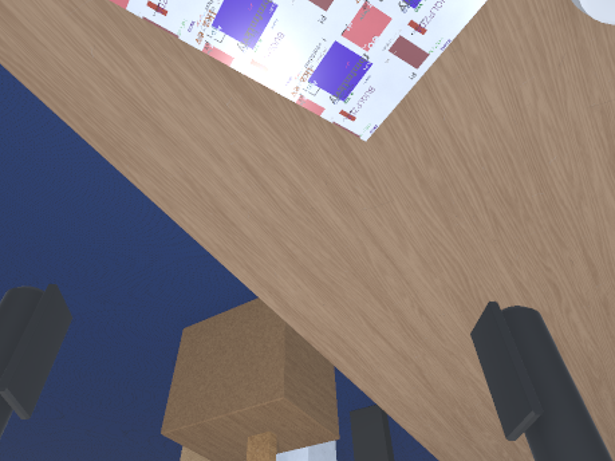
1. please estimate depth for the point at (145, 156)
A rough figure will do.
44 centimeters, roughly.
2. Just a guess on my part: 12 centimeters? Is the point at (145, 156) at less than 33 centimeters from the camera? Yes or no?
no
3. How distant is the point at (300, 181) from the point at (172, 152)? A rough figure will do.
About 14 centimeters apart.
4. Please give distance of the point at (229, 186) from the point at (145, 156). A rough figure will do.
About 9 centimeters.
